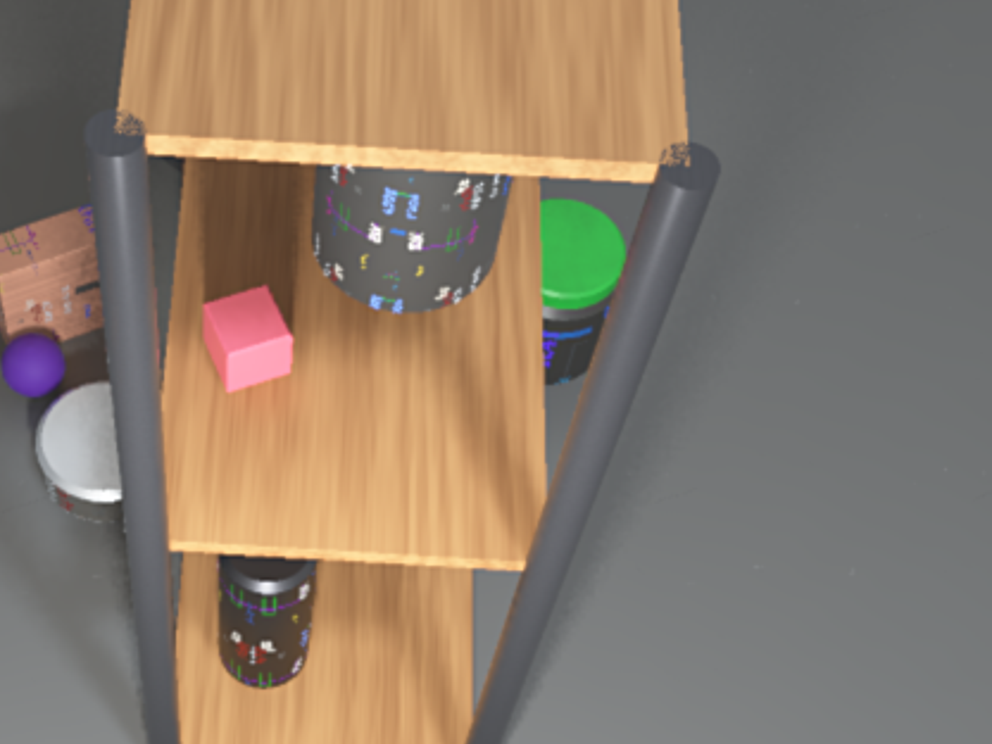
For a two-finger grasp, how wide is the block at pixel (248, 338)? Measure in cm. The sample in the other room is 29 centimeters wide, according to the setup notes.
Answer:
Around 3.5 centimeters across.
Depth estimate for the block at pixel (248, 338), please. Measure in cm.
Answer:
Looks like 78.3 centimeters.
